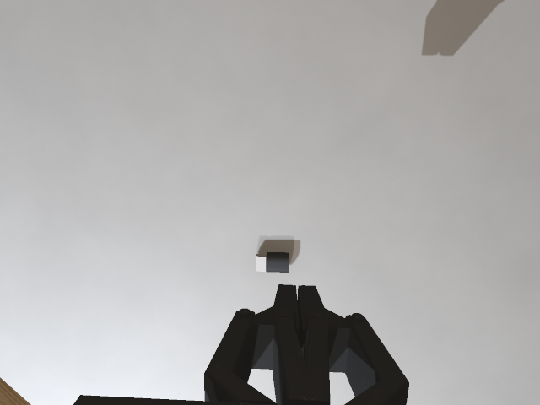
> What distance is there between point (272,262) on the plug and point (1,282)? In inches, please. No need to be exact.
As the crow flies, point (272,262) on the plug to point (1,282) is 9 inches.
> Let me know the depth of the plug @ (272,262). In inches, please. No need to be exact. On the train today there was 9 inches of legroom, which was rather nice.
The plug @ (272,262) is at a depth of 10 inches.
